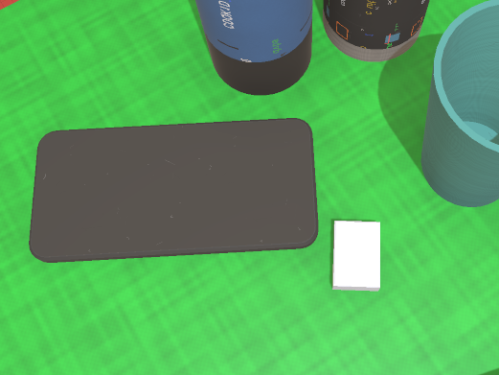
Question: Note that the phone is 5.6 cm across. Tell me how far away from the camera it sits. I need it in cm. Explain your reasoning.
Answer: True span = 5.6 cm (given)
Endpoints: (167, 125), (174, 255)
Span in pixels = sqrt((174 - 167)**2 + (255 - 125)**2) = 130 px
Focal length ~ 680 px
Distance from the camera = focal length * true span / span in pixels = 680 * 5.6 / 130 = 29.3 cm
